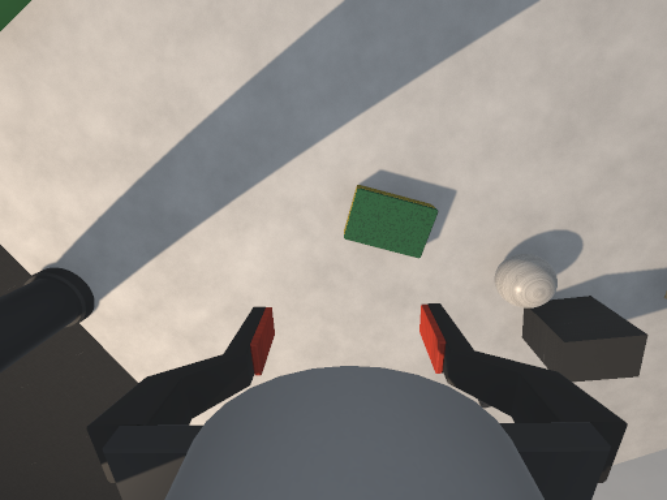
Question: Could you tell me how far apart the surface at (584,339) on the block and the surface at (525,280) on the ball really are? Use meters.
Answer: 0.09 meters

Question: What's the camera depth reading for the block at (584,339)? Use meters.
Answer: 0.358 meters

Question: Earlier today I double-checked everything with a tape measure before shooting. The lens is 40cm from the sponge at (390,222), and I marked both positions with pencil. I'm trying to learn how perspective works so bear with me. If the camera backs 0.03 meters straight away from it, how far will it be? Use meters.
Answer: 0.43 meters

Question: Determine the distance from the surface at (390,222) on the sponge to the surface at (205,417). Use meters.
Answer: 0.488 meters

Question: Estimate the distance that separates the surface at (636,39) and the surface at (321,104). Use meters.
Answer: 0.353 meters

